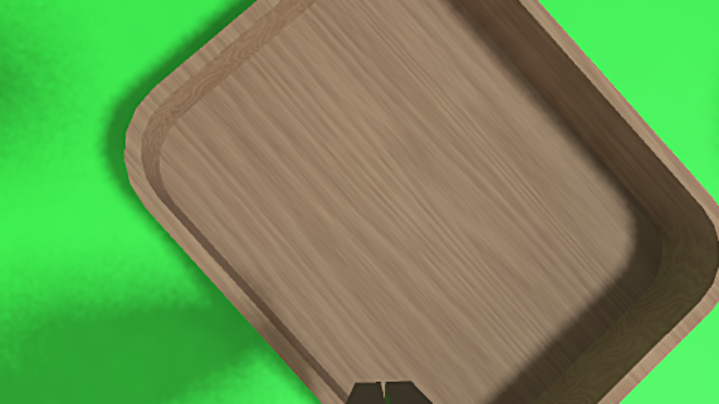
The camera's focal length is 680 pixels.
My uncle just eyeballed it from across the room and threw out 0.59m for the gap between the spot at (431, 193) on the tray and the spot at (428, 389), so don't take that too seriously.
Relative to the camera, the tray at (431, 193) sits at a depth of 0.207m.
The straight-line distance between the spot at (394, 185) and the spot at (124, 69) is 0.088m.
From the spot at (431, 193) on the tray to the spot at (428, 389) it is 0.059m.
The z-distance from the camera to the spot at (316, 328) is 0.201m.
